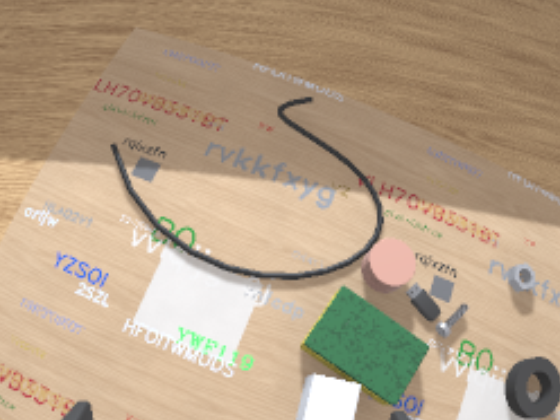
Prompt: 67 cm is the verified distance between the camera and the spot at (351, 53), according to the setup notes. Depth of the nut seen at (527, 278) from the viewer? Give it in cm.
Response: The camera is 55.8 cm from the nut seen at (527, 278).

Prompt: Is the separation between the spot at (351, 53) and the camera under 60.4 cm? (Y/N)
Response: N

